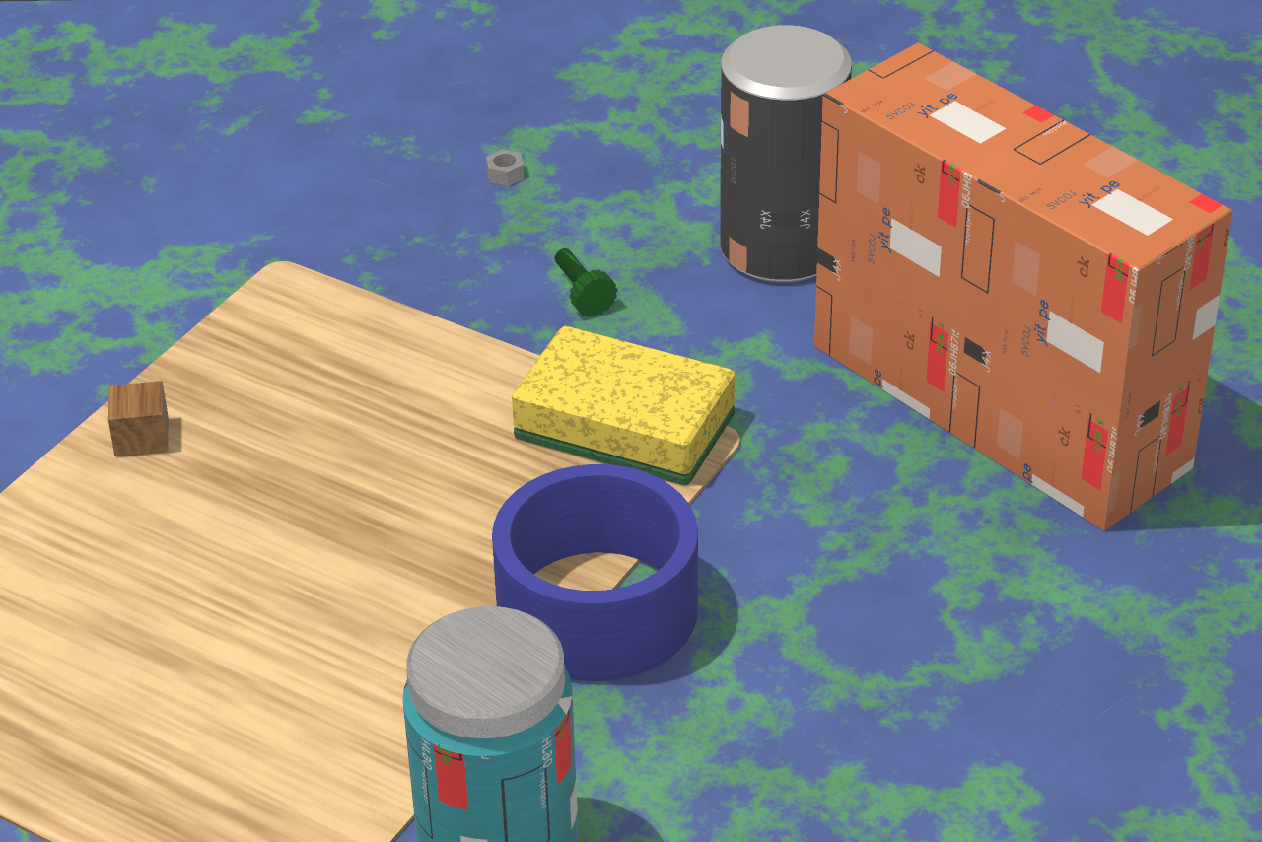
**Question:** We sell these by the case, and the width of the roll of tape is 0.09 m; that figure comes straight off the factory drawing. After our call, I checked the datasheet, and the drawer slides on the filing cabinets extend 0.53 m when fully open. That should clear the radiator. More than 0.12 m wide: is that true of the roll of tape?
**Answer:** No

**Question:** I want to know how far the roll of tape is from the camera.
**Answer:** 1.27 m from the camera.

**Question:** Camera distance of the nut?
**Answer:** The depth is 1.51 m.

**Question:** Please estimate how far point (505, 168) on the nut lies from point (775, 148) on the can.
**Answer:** 0.19 m

